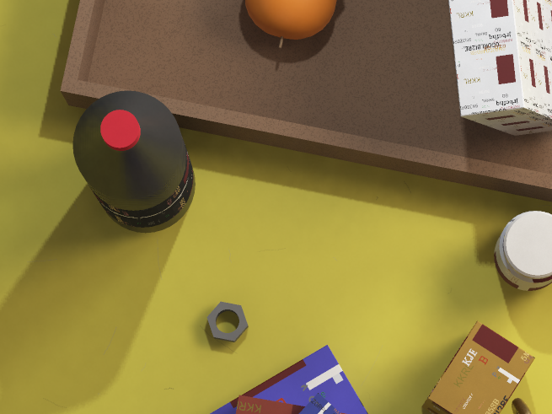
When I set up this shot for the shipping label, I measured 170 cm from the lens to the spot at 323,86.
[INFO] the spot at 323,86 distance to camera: 170 cm
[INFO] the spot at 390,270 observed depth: 169 cm
